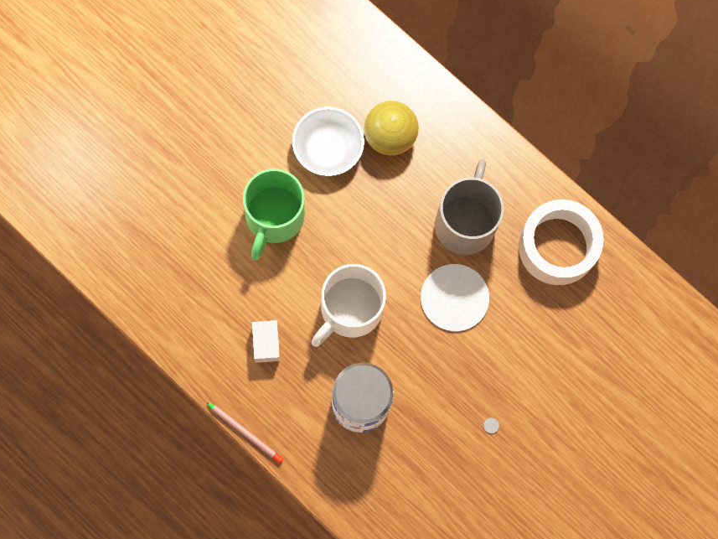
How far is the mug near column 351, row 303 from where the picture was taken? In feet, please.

6.5 feet.

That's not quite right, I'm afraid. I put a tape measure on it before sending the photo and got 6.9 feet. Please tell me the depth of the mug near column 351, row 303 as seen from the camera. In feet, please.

The camera is 6.9 feet from the mug near column 351, row 303.

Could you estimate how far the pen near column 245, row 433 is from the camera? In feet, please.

6.7 feet from the camera.

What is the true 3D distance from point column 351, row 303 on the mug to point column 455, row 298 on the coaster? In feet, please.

It comes to 0.5 feet.

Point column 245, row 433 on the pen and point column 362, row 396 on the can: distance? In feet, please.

Straight line: 0.6 feet.

